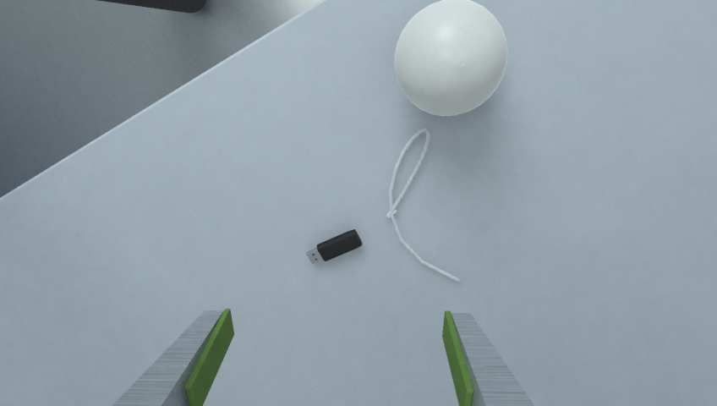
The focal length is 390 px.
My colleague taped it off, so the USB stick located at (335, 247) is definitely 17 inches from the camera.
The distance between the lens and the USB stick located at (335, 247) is 17 inches.
